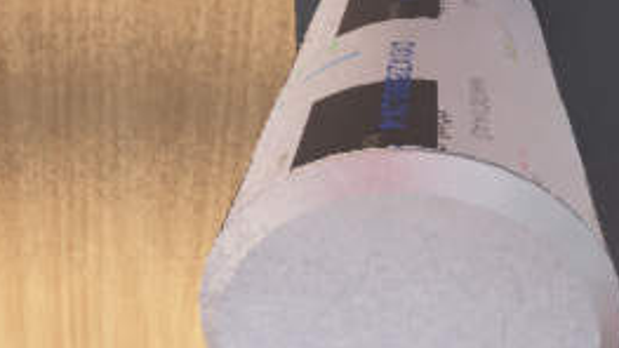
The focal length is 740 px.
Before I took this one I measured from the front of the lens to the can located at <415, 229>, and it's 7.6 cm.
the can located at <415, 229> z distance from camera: 7.6 cm
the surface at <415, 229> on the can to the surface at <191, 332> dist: 15.9 cm
